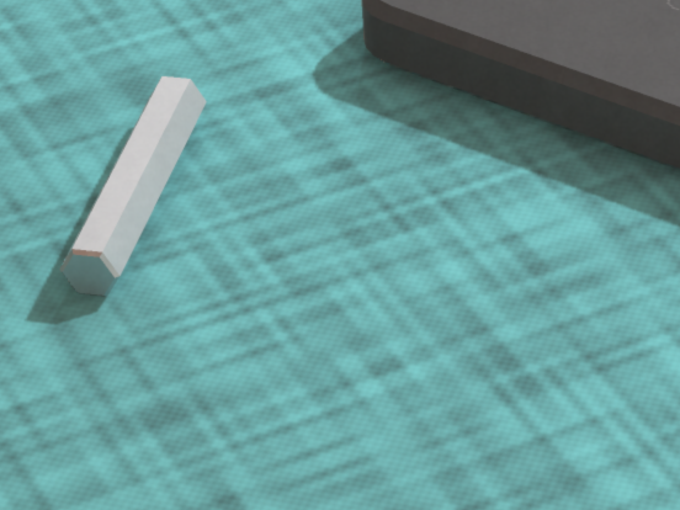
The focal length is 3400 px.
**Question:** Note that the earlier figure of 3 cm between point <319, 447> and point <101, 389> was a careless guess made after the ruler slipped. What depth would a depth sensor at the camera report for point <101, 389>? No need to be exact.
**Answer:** 50 cm

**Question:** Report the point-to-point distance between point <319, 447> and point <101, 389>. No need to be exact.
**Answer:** 4 cm

